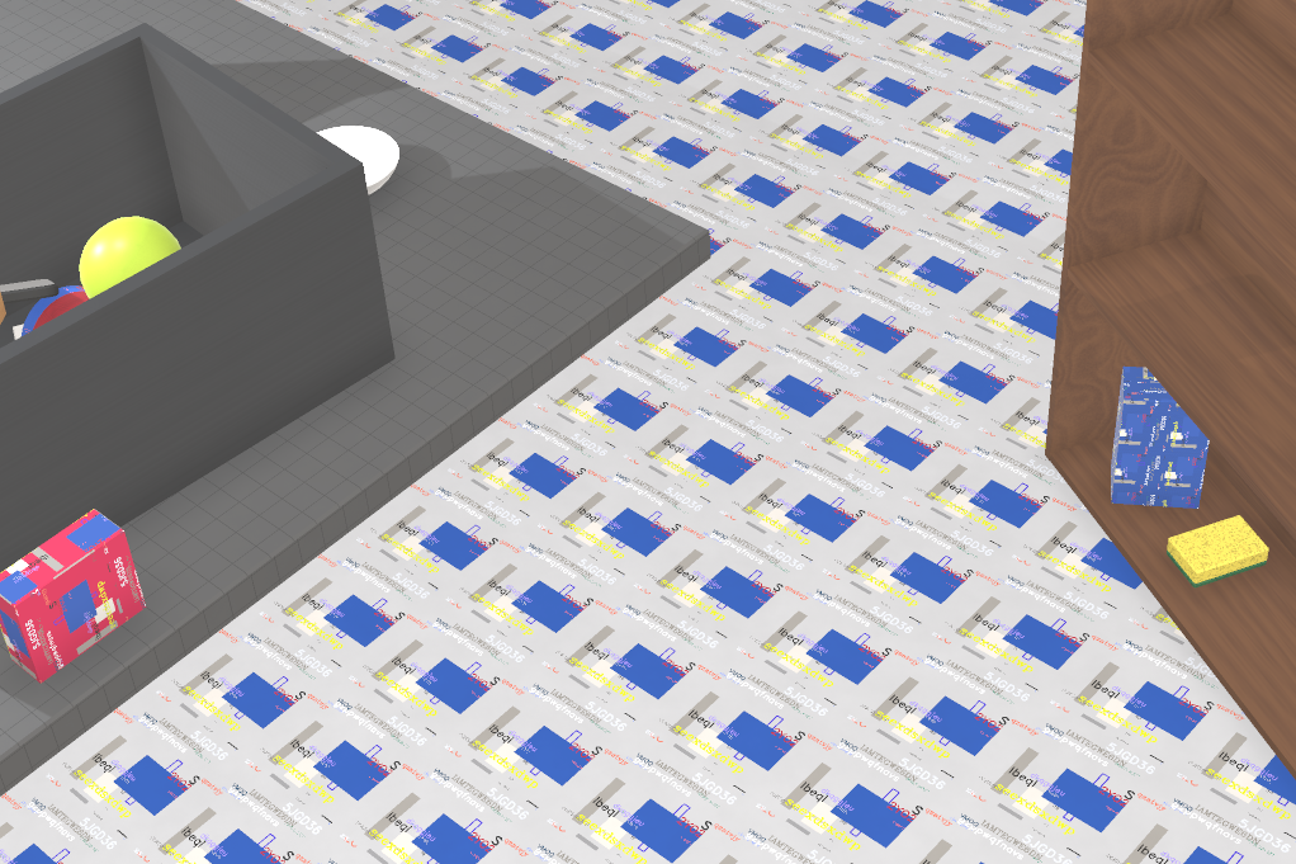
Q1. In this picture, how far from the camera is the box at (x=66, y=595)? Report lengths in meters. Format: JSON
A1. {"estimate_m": 1.33}

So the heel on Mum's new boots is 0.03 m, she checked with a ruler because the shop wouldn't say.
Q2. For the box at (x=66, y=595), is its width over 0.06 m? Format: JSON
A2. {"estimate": true}

